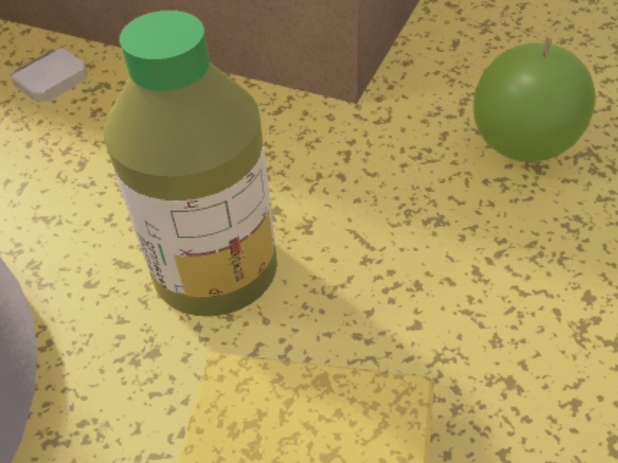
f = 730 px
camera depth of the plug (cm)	44.4
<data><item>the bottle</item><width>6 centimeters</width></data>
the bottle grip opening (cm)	6
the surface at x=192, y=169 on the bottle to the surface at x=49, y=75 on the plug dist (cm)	22.7
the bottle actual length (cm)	13.4
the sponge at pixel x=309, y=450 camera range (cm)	26.5
